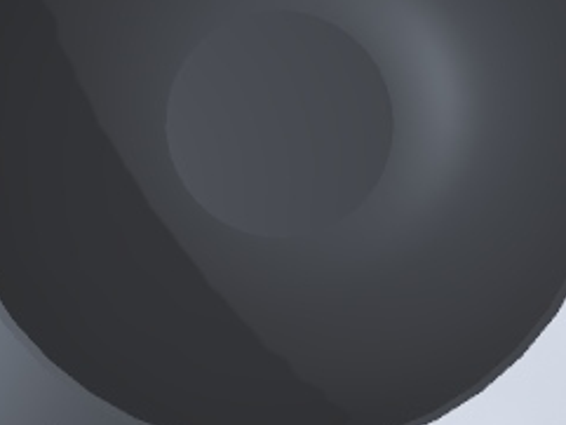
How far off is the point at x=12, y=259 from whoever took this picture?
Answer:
26.2cm.
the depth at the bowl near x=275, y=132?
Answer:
28.8cm.
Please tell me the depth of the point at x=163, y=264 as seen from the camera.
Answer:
29.3cm.
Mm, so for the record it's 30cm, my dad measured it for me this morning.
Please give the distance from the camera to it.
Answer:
30cm.
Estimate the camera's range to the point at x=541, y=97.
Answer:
26.5cm.
